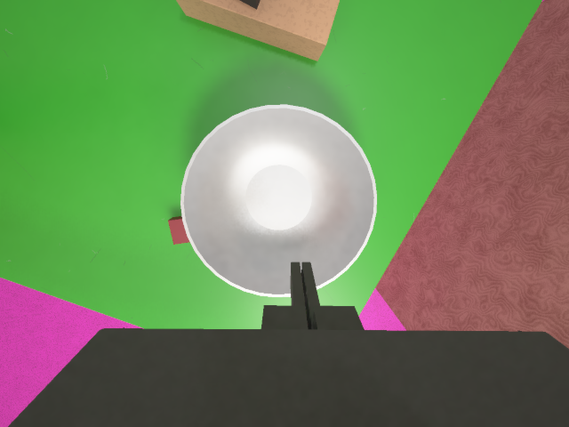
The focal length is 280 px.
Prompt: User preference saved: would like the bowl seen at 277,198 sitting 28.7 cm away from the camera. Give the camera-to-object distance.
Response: 32.8 cm.

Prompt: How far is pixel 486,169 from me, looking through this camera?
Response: 74.3 cm.

